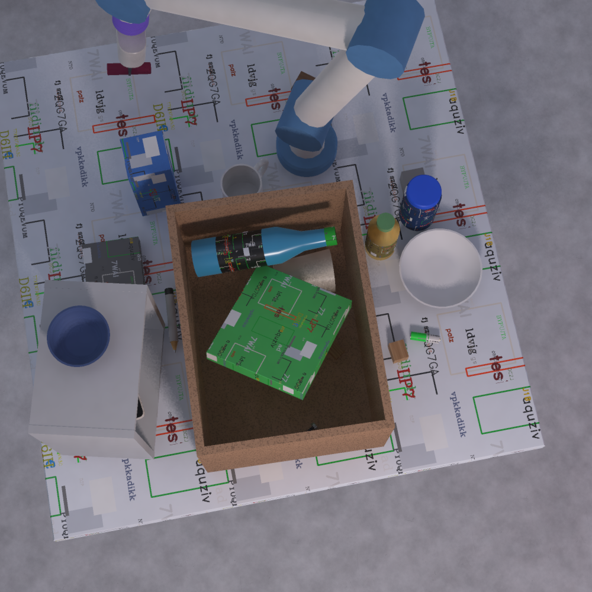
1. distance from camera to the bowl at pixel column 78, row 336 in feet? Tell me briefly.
Close to 5.6 feet.
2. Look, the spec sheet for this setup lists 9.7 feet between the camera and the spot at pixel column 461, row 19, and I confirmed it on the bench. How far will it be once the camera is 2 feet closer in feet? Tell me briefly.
Going by the figure you gave, it's 7.7 feet.
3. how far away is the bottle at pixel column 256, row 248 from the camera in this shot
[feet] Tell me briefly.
It's 6 feet away.
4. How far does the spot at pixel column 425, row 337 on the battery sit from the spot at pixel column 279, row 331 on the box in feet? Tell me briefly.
1 foot
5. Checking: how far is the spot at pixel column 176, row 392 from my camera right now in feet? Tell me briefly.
6.5 feet.
